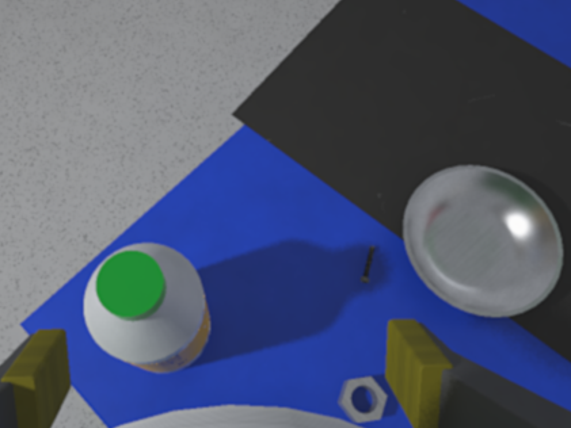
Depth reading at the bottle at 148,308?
around 230mm
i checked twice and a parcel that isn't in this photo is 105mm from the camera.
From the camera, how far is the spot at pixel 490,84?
around 454mm
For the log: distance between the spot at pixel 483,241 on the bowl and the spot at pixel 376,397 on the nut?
around 138mm
